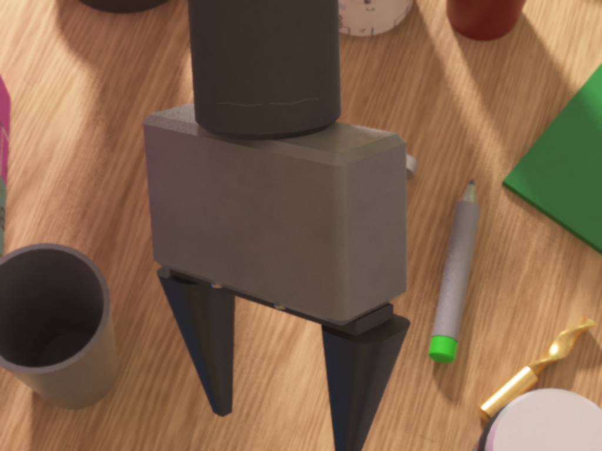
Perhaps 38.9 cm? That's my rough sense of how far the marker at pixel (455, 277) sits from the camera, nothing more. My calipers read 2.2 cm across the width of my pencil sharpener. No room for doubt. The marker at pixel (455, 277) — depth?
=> 69.9 cm
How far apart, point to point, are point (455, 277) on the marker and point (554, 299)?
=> 6.1 cm
